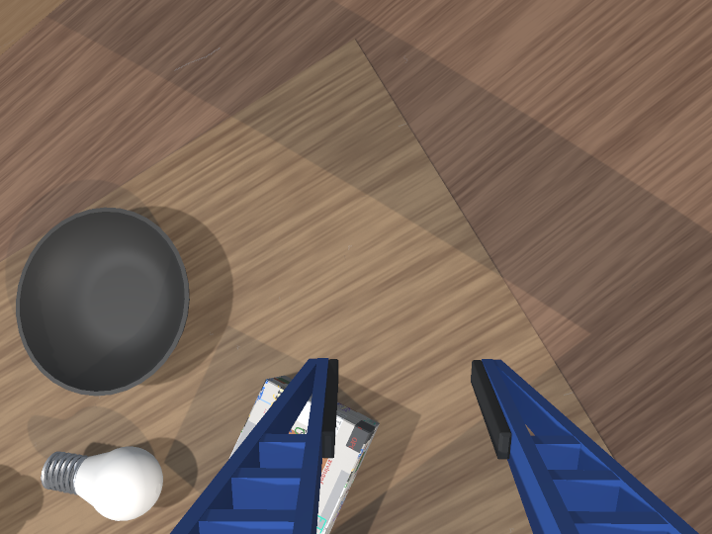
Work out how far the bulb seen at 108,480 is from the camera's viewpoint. 39.8 centimeters.
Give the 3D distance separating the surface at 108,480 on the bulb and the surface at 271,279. 16.6 centimeters.
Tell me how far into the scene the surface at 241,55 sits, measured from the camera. 46.7 centimeters.
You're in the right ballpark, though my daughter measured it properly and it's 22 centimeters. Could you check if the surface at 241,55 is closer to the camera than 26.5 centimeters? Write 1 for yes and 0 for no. 1
